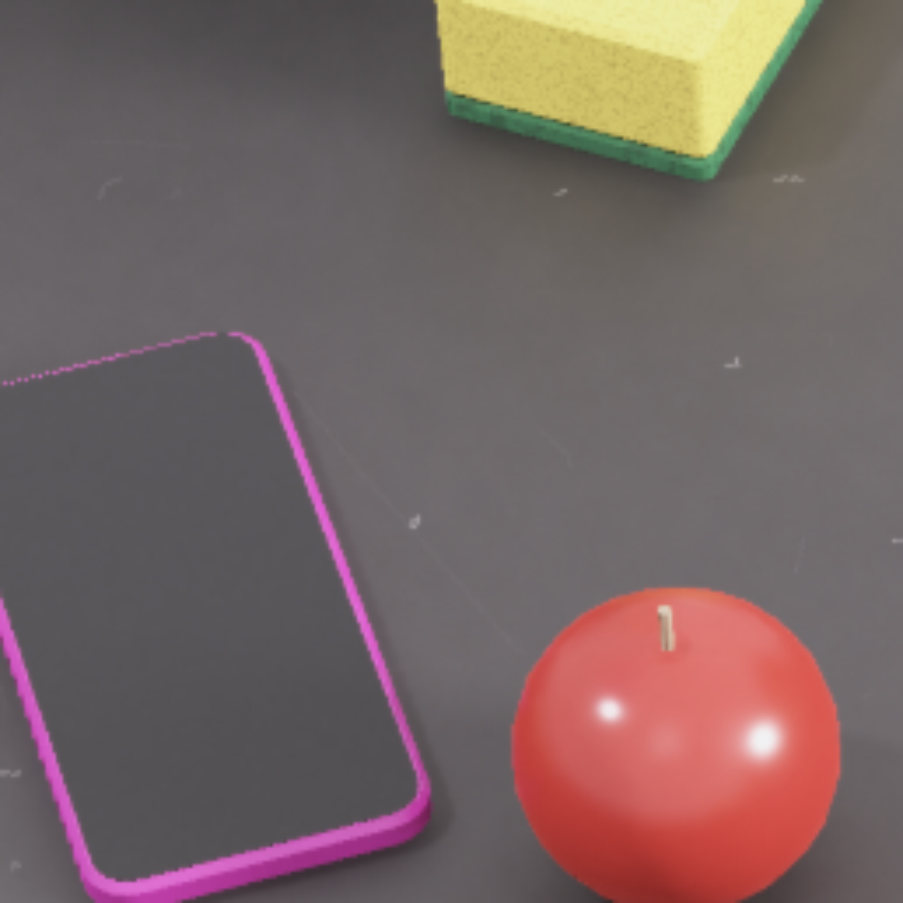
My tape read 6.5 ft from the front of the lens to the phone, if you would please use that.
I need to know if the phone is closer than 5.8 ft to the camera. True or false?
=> false
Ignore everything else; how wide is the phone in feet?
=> 0.3 ft
